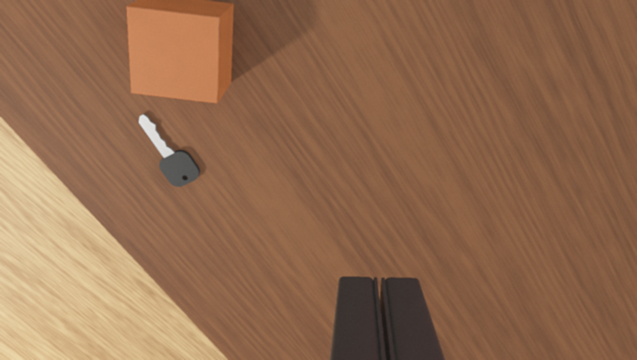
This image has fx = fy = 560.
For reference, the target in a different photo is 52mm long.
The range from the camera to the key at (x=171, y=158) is 380mm.
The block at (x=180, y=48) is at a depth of 308mm.
